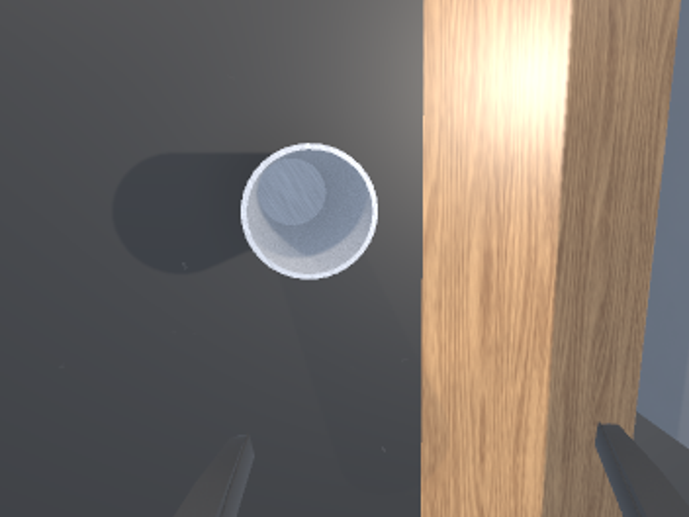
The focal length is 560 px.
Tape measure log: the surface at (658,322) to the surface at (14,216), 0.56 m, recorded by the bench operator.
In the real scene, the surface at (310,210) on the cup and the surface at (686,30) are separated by 0.423 m, point to point.
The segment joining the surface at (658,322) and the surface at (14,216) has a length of 0.56 m.
